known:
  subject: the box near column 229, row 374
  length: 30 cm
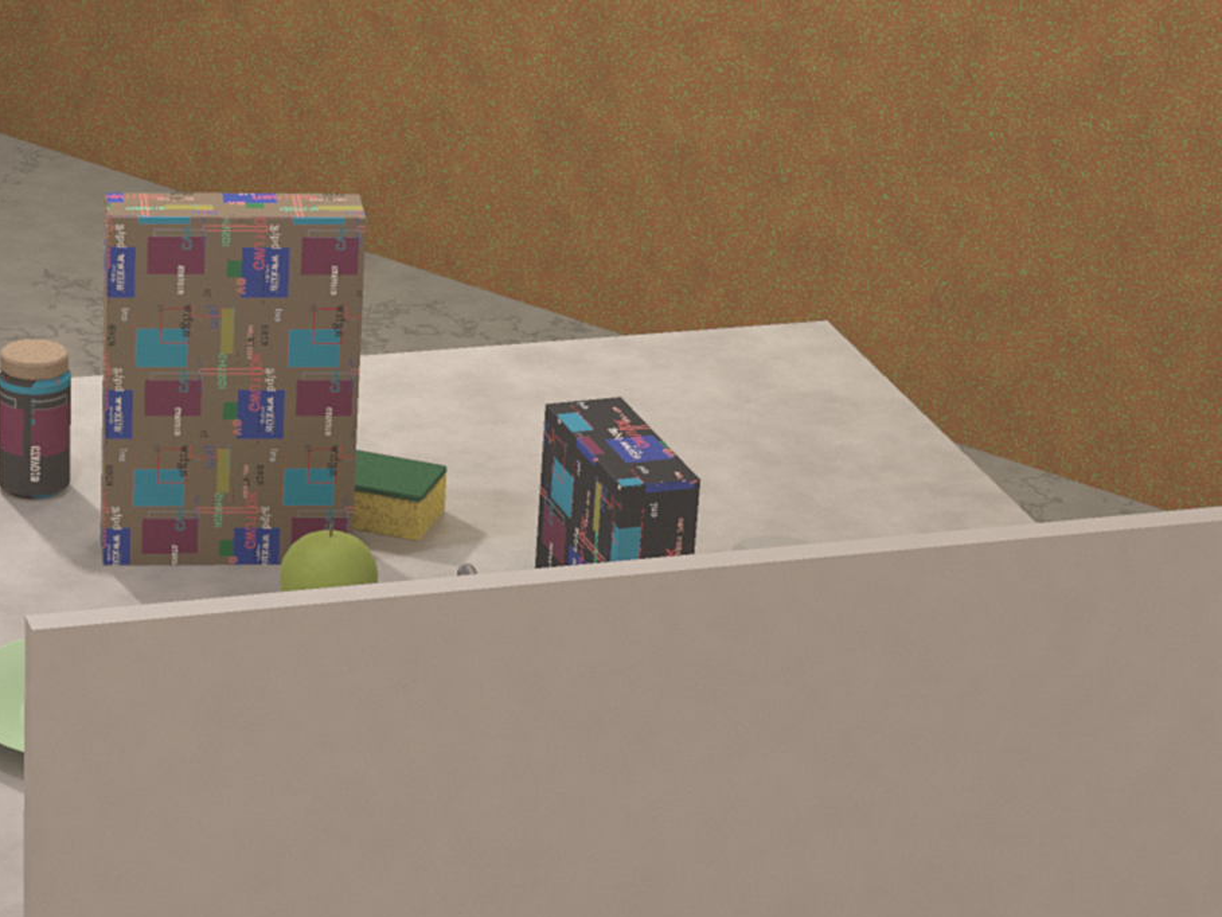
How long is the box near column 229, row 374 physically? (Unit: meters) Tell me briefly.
You said it's 0.3 m.
